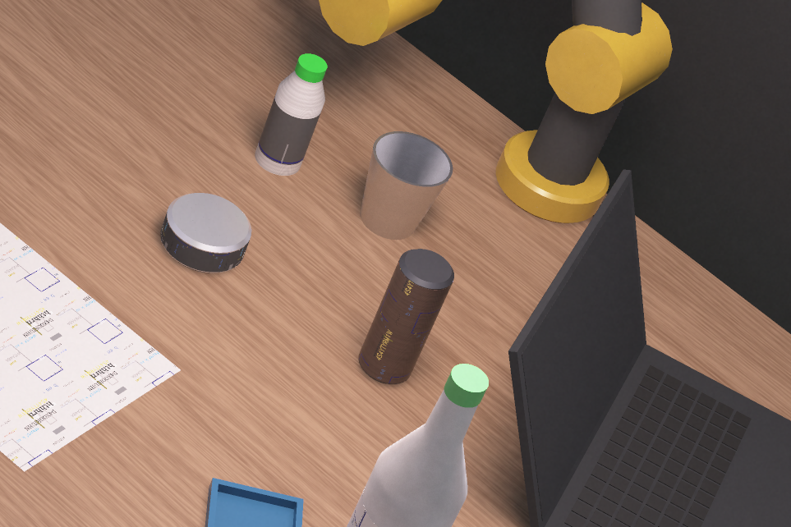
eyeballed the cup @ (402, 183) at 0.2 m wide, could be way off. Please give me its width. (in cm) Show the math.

Depth ≈ 223.6 cm
Endpoints: (366, 179), (439, 193)
Size in the image = √((439 - 366)² + (193 - 179)²) = 74 px
Focal length ≈ 2240 px
Real size = depth · size in the image / focal length = 223.6 · 74 / 2240 = 7.4 cm
